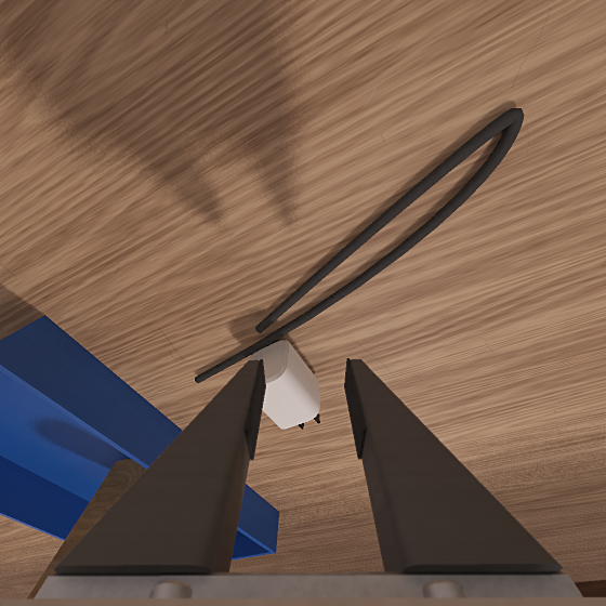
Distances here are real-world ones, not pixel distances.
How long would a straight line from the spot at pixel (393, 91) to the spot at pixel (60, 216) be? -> ~17 centimetres
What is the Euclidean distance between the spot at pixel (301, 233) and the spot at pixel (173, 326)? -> ~10 centimetres
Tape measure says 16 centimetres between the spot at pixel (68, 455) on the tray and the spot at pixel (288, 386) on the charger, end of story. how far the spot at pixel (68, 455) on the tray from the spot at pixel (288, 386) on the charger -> 16 centimetres
